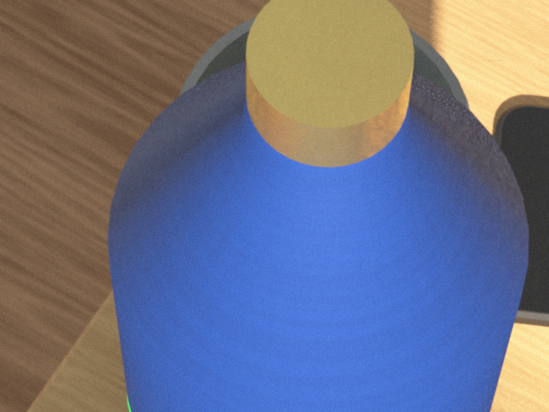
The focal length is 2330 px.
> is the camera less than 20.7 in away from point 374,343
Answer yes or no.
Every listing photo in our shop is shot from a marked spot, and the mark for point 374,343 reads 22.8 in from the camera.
no
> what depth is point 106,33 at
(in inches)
75.4 in
